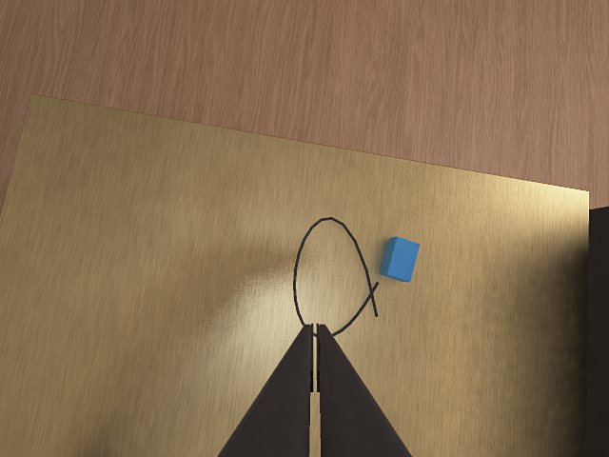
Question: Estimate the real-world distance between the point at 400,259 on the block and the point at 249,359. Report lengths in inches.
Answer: about 9 inches

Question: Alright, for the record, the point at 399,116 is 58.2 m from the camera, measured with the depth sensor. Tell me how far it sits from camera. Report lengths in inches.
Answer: Roughly 58.2 inches. The 58.2 m figure must have the wrong number or unit.

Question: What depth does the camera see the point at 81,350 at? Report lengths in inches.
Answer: about 15.3 inches

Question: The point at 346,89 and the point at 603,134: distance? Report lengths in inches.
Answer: about 51 inches

